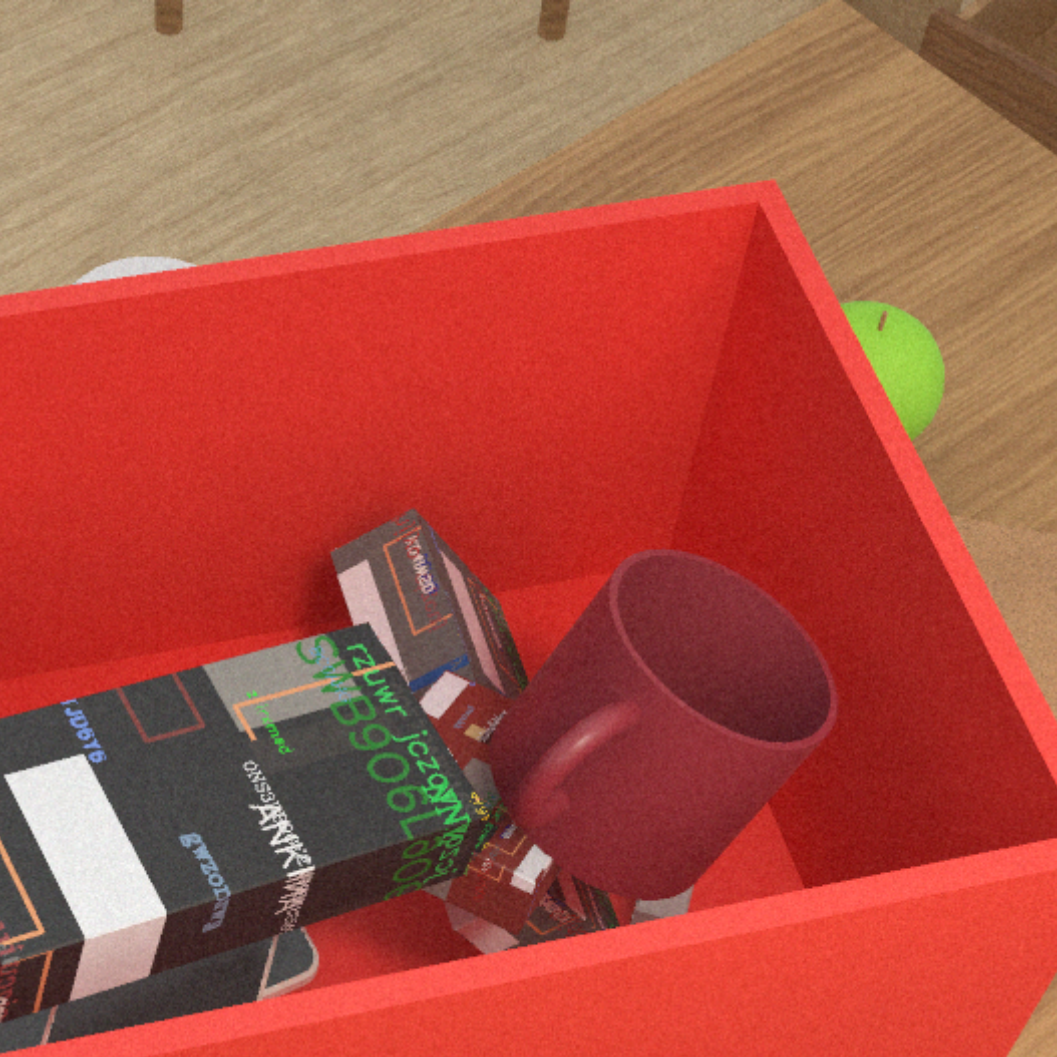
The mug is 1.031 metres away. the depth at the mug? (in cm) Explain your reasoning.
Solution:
Distance from the camera = 103.1 cm (your figure)
So the depth is 103.1 cm.
